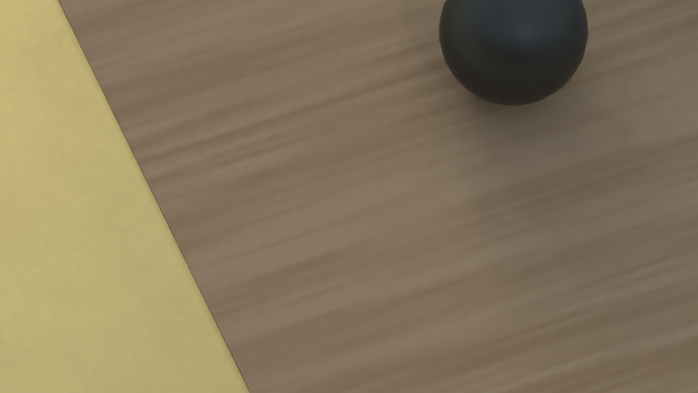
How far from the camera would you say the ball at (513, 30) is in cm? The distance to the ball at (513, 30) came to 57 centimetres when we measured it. 57 centimetres.
